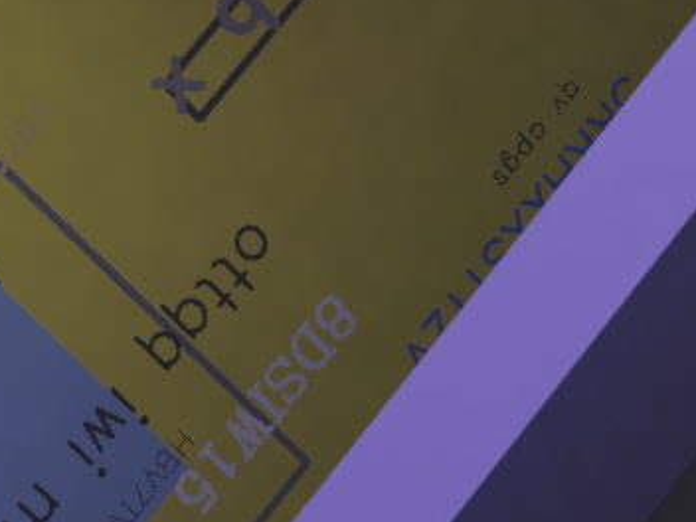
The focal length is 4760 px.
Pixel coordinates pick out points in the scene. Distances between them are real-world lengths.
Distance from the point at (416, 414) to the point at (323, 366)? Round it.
12 centimetres
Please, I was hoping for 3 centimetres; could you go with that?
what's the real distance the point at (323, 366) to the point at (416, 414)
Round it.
12 centimetres
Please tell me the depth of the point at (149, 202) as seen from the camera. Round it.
62 centimetres
